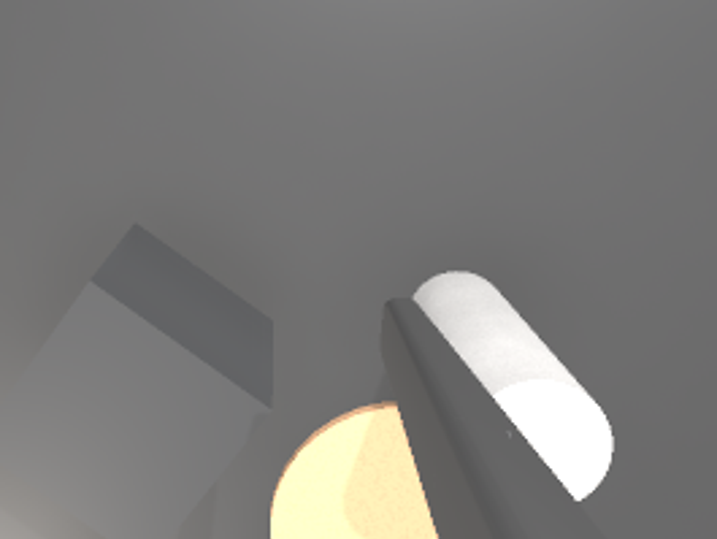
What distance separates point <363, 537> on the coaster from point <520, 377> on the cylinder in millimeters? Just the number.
131
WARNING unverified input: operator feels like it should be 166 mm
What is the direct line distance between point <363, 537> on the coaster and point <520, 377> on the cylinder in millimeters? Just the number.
131
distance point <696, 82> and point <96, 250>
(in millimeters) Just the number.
218
